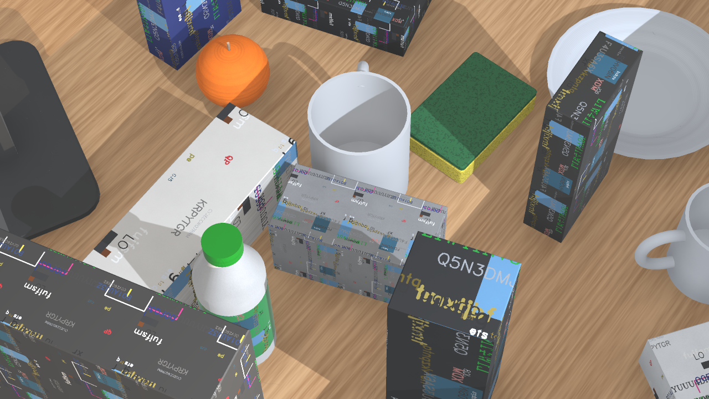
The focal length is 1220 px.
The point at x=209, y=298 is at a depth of 91.4 cm.
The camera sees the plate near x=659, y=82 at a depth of 115.5 cm.
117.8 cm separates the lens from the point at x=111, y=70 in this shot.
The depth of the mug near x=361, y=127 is 110.6 cm.
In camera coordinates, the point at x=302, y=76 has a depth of 117 cm.
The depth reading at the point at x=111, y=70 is 117.8 cm.
